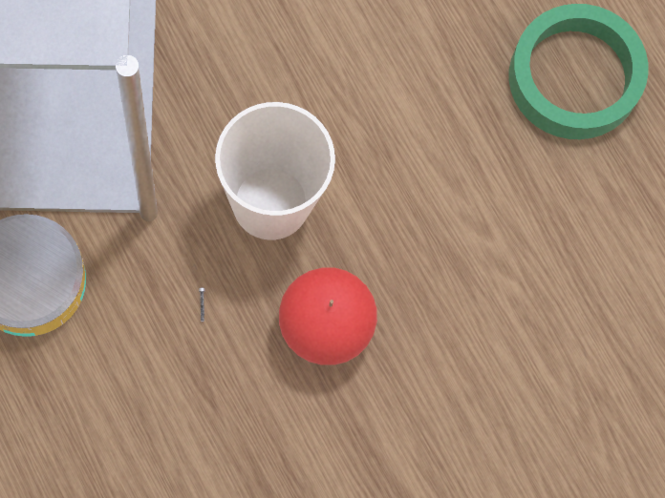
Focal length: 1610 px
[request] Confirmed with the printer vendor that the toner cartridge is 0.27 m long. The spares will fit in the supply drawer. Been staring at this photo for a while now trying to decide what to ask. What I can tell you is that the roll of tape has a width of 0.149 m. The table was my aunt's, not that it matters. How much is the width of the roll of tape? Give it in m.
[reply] 0.149 m
